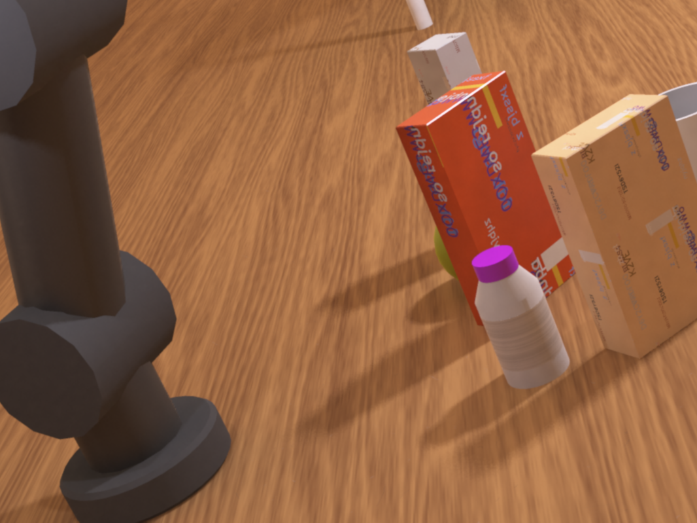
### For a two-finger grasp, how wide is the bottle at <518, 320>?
around 4.7 centimetres

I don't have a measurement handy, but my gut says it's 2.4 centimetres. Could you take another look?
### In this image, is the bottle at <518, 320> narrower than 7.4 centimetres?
yes

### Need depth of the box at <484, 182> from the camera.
around 97.9 centimetres

